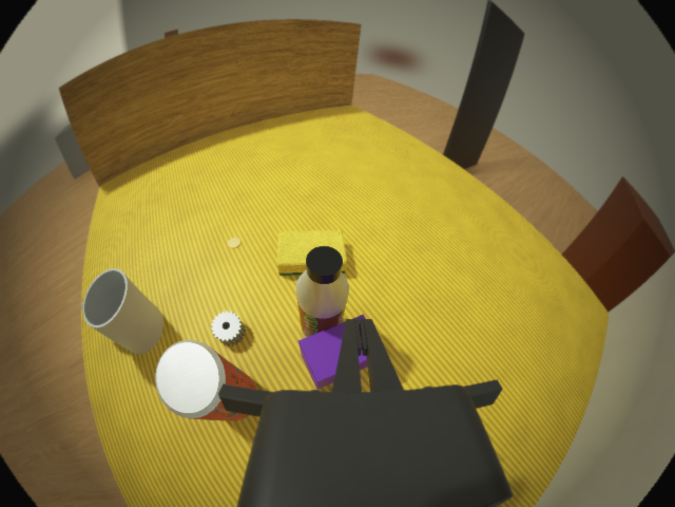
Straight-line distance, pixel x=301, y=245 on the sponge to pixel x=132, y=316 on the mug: 25.5cm.
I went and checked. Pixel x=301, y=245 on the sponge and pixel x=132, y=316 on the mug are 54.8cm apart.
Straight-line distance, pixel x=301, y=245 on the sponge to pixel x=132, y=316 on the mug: 54.8cm.
